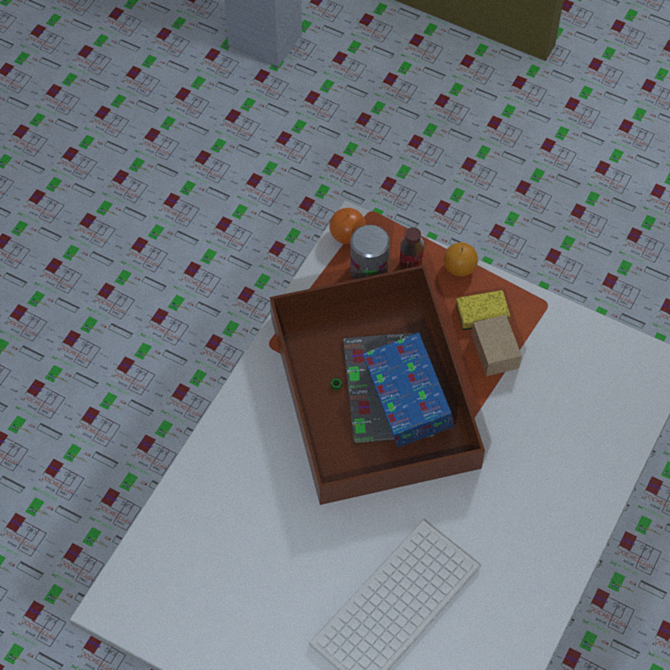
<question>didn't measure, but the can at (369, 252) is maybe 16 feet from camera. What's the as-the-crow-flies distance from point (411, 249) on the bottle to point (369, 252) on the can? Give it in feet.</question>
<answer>0.3</answer>
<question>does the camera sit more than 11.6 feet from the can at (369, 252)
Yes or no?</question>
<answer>No</answer>
